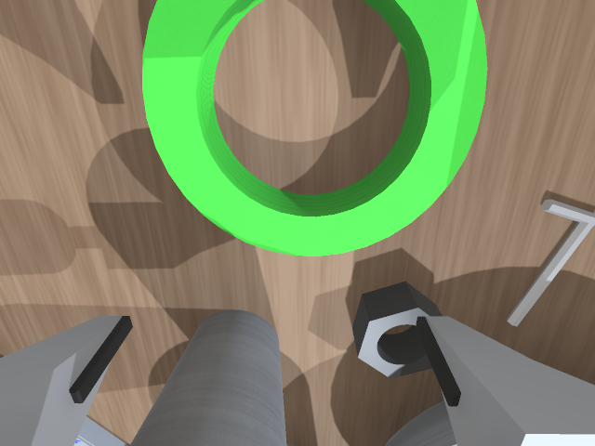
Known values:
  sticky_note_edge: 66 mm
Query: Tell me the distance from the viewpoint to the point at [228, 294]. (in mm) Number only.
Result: 171
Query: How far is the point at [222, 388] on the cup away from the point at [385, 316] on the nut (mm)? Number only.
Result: 74
